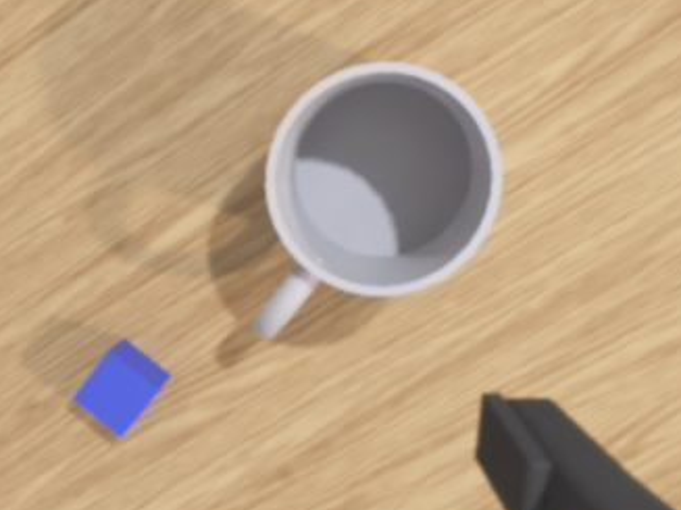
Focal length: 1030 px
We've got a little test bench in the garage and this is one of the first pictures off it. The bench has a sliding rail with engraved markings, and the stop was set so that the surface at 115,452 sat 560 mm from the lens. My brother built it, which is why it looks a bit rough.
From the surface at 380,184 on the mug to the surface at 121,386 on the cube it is 168 mm.
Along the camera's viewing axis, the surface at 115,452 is 560 mm out.
